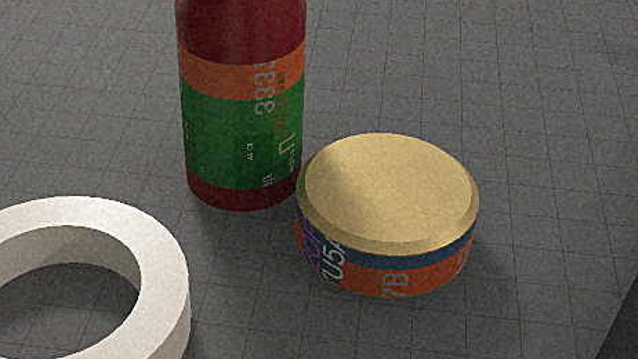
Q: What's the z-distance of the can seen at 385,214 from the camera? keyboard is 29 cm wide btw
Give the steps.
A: True size: about 8.0 cm
Opposite edges: (296, 212), (476, 218)
Size in the image = sqrt((476 - 296)^2 + (218 - 212)^2) = 180 px
Focal length: about 900 px
Distance = focal length * true size / size in the image = 900 * 8.0 / 180 = 40.0 cm
